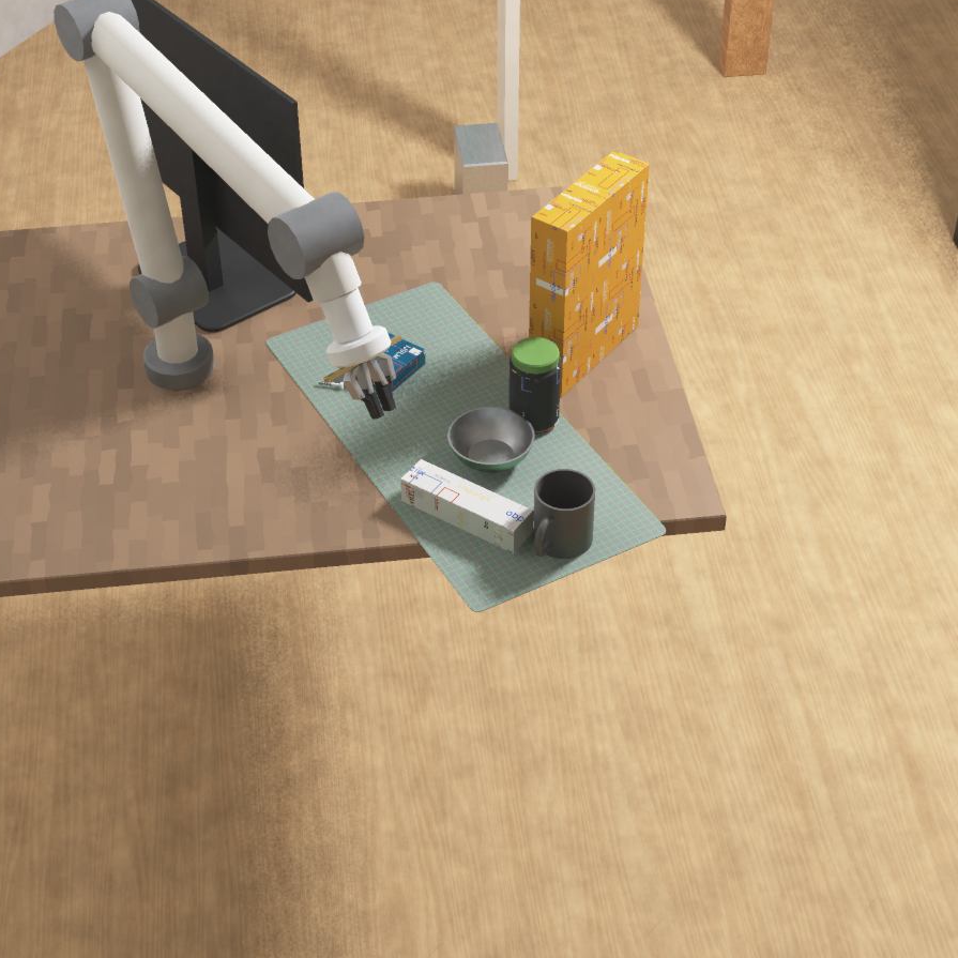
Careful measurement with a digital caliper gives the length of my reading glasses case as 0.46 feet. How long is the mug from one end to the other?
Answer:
Approx. 0.4 feet
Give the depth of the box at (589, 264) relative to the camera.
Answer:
Approx. 8.1 feet
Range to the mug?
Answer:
Approx. 7.4 feet
